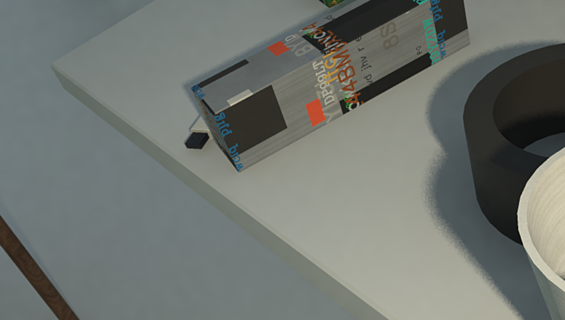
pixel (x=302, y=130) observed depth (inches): 18
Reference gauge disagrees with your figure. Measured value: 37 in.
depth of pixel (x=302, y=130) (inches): 37
